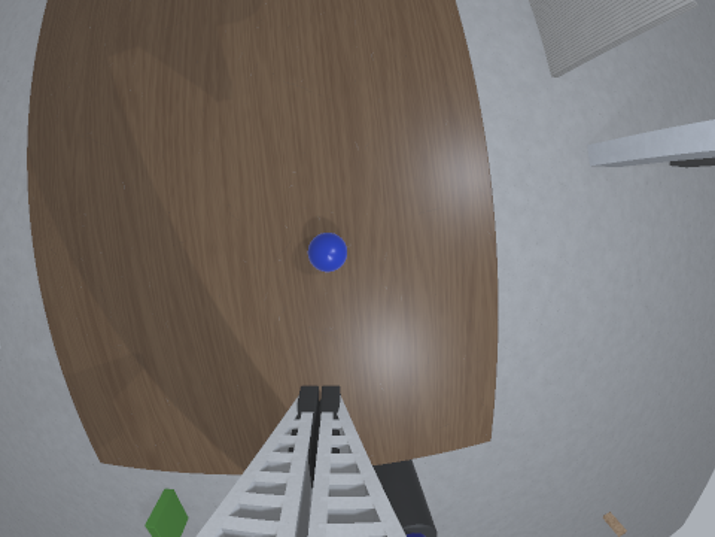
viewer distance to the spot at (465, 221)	14.5 in
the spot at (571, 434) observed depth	59.8 in
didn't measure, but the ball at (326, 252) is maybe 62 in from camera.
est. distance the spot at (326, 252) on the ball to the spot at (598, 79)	71.4 in
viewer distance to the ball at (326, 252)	12.7 in
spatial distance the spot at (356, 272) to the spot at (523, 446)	67.3 in
